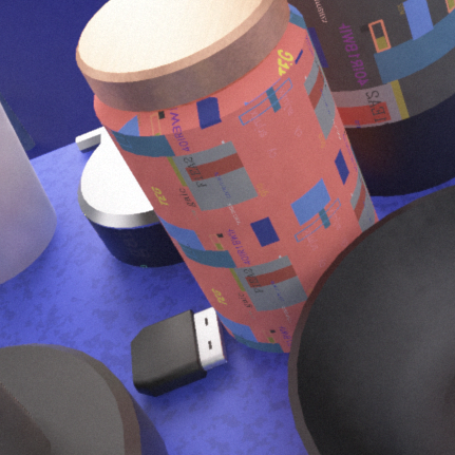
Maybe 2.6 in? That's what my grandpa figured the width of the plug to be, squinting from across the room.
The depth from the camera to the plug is 13.1 in.
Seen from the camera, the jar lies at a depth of 10 in.
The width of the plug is 1.5 in.
